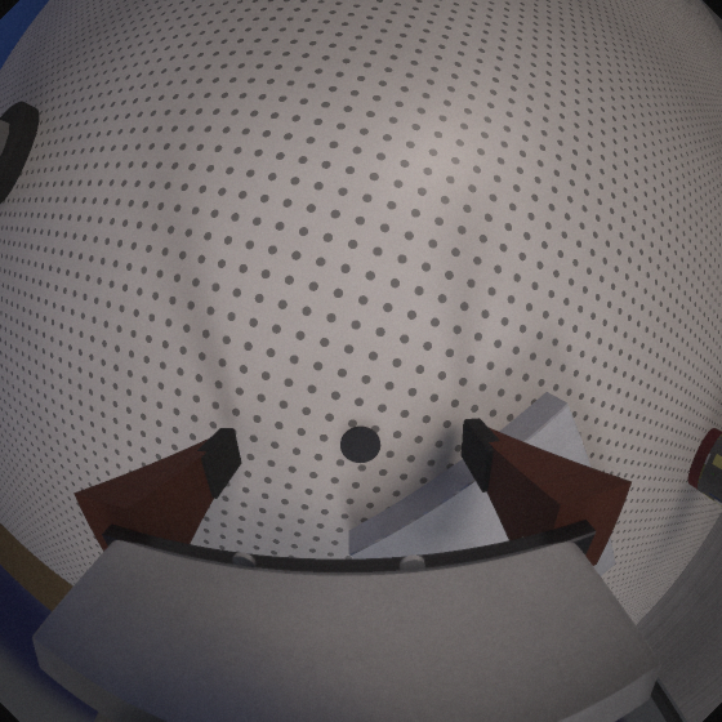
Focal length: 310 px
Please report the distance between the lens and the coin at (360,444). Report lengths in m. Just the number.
0.137

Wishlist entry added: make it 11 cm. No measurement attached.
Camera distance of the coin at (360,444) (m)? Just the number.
0.137

